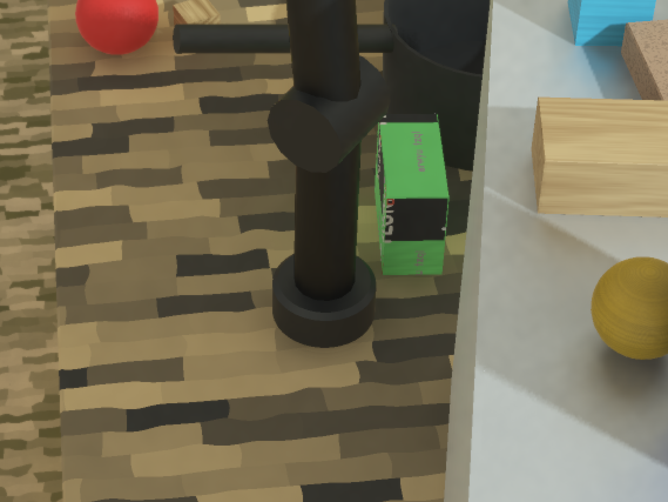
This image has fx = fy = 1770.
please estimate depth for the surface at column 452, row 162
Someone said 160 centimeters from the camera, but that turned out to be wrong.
The depth is 137.1 centimeters.

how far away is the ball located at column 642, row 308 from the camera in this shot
It's roughly 72.4 centimeters from the lens.

